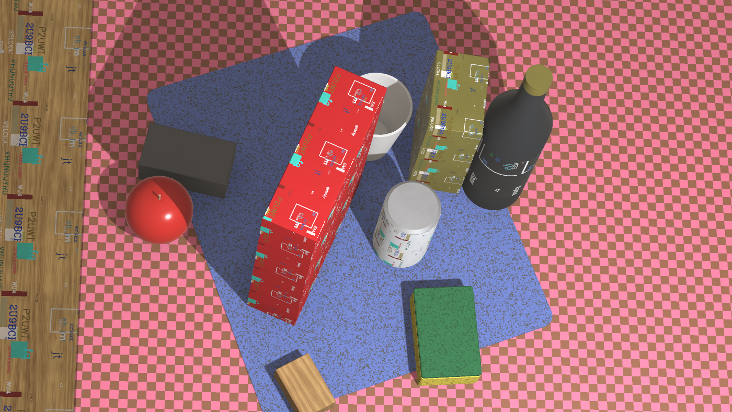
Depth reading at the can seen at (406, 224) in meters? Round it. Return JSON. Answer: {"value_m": 2.3}
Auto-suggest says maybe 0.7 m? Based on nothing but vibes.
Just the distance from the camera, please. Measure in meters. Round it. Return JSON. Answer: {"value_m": 2.3}
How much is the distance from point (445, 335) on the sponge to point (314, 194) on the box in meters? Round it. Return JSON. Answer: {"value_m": 0.3}
